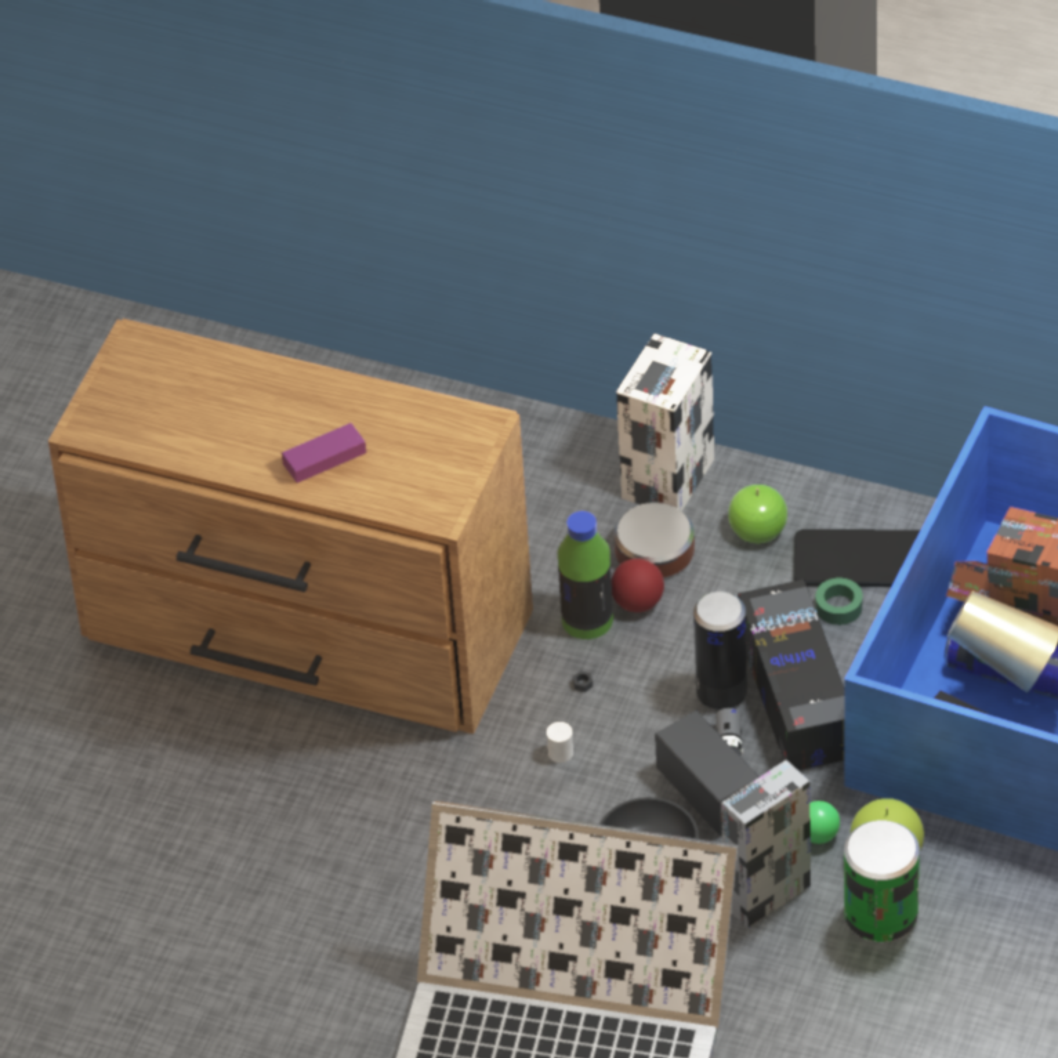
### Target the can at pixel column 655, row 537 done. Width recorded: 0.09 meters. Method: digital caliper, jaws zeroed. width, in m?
0.09 meters

